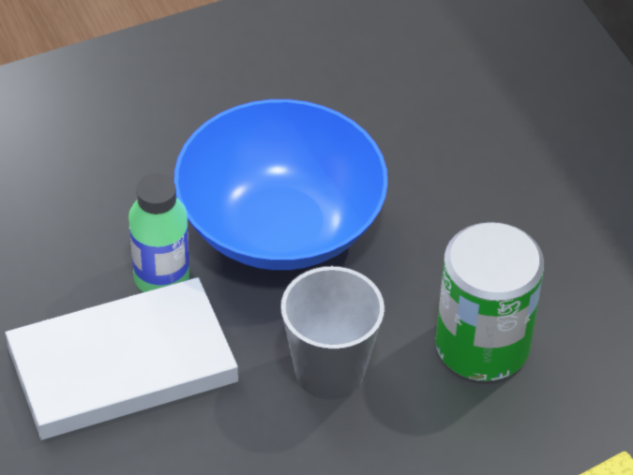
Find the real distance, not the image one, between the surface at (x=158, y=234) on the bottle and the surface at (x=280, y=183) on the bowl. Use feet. approx. 0.5 feet
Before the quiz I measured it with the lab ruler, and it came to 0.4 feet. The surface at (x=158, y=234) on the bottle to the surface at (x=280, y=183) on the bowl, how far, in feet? 0.4 feet
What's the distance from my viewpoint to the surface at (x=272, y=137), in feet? approx. 4.1 feet
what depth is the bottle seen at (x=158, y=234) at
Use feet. approx. 3.8 feet
